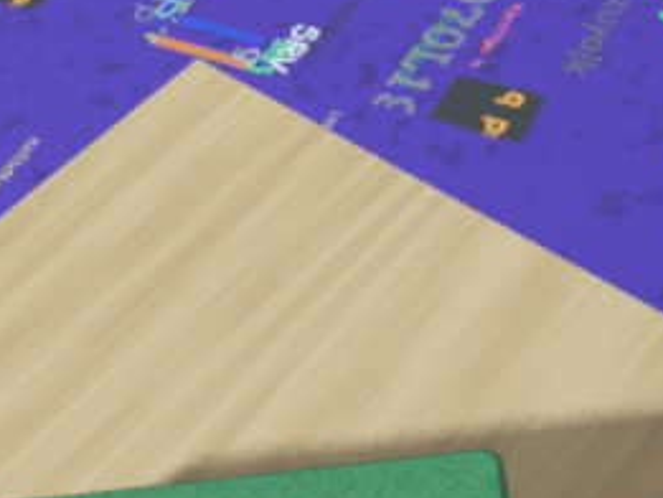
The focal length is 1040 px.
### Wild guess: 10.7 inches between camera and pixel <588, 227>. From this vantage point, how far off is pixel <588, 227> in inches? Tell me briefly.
Estimated at 8.2 inches.

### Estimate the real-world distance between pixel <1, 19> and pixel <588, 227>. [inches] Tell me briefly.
Around 7.1 inches.

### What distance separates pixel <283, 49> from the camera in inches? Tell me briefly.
Approximately 10.4 inches.

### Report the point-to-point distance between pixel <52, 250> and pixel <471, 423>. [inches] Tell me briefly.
4.2 inches or so.

